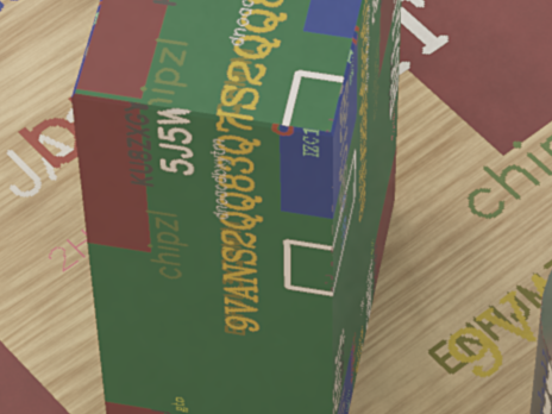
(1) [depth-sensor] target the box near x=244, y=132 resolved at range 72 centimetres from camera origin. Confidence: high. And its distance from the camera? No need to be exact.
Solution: 72 centimetres.
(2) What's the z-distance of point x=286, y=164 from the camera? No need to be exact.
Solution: 73 centimetres.
